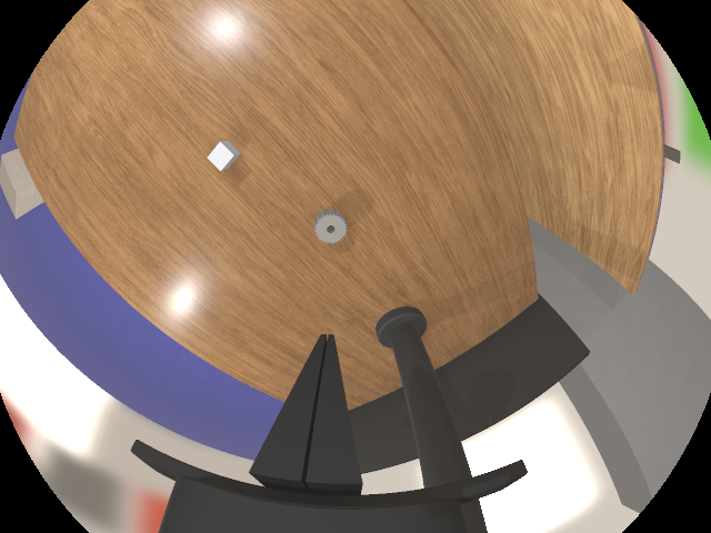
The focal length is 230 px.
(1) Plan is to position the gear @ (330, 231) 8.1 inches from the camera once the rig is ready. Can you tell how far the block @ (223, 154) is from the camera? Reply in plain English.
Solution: Maybe 8 inches.
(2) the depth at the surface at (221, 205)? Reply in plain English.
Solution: 10 inches, roughly.
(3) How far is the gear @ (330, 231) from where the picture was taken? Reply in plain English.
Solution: Looks like 10.9 inches.
